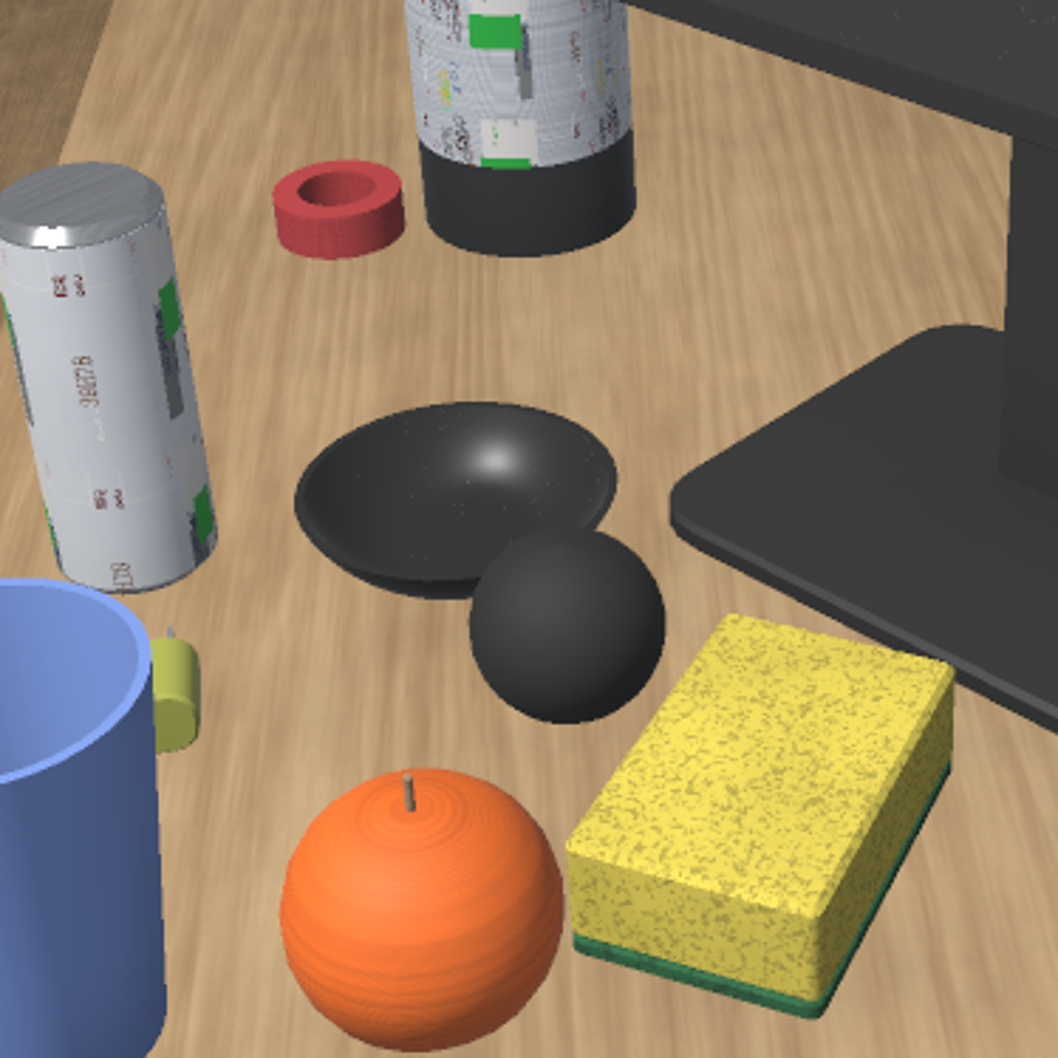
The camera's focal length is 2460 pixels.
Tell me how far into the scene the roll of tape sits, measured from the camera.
98.9 centimetres

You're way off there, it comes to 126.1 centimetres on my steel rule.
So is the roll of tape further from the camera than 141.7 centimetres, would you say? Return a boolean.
false

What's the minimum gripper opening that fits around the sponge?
9.9 centimetres

